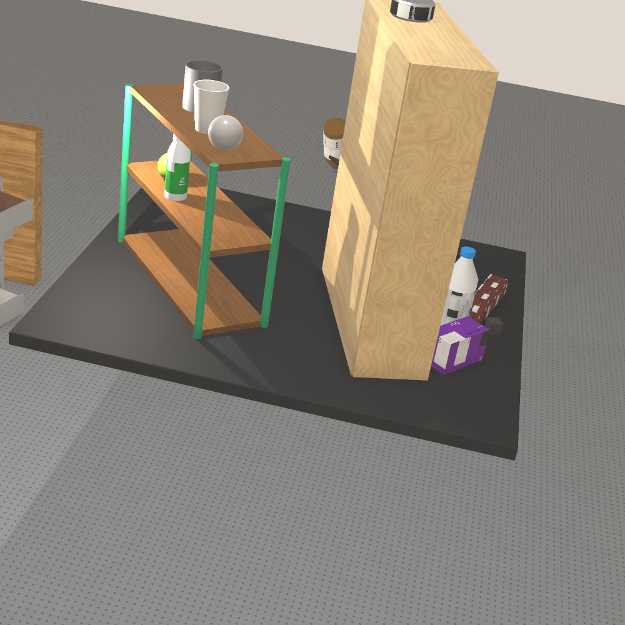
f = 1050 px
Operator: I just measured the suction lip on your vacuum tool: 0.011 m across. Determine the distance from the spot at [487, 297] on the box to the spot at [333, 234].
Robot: About 0.38 m apart.
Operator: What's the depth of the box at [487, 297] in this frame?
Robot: 2.38 m, roughly.
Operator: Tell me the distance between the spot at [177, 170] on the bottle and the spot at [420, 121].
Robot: About 0.59 m apart.
